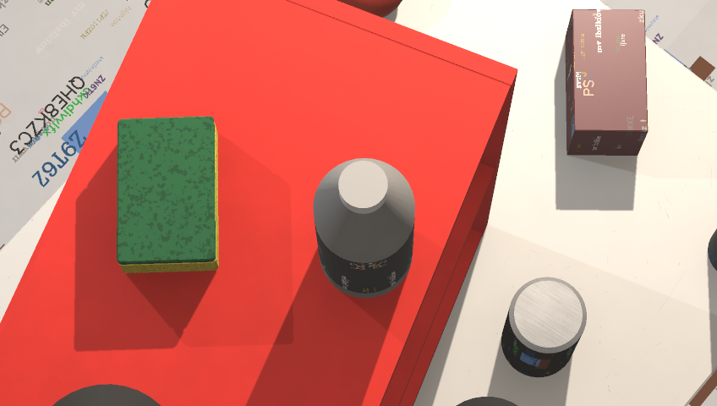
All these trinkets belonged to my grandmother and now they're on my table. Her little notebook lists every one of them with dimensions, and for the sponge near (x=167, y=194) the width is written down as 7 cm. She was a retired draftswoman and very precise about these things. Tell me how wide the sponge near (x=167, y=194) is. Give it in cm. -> 7cm
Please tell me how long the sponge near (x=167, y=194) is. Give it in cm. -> approx. 10.8cm
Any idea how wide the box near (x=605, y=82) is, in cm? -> approx. 7.8cm
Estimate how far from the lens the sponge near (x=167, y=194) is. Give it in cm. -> approx. 133.7cm
